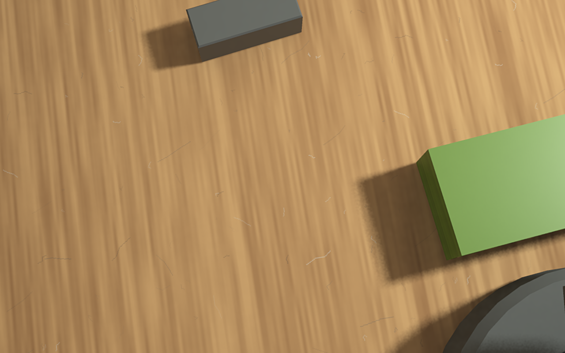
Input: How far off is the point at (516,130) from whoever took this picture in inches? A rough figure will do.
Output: Approx. 11 inches
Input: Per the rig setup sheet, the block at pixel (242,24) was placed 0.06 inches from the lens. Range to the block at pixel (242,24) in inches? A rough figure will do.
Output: That 0.06 inches doesn't fit this picture. I'd estimate 12 inches.
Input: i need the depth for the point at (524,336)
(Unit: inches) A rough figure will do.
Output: Approx. 10 inches
